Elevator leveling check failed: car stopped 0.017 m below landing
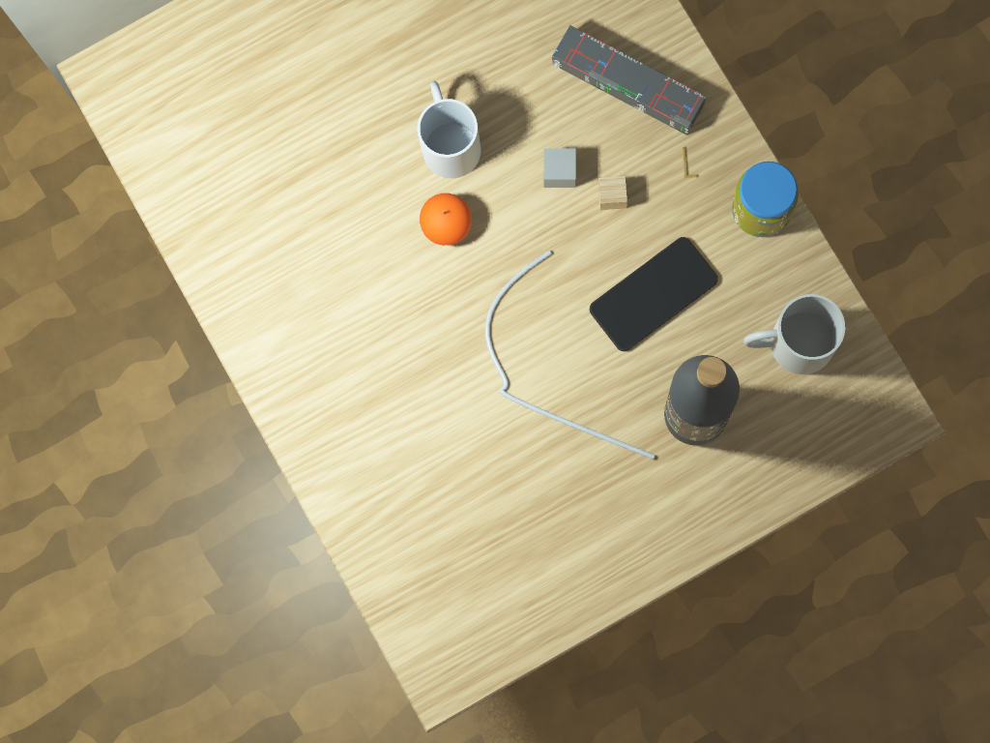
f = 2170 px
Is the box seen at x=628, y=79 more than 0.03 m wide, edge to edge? yes
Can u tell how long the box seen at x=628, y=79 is 0.19 m
